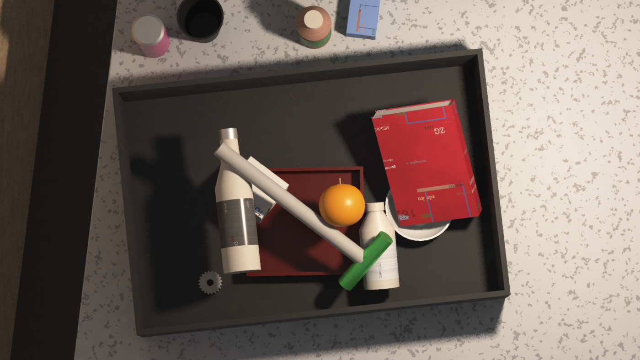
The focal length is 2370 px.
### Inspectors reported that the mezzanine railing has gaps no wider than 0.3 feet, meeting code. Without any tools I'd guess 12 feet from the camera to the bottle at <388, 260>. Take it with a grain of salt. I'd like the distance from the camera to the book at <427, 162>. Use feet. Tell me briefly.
I'd say 12.5 feet.

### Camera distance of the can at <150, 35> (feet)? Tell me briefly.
Roughly 12.5 feet from the viewpoint.

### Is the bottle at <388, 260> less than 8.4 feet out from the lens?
no

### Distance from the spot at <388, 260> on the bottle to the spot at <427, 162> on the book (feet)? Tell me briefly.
0.6 feet

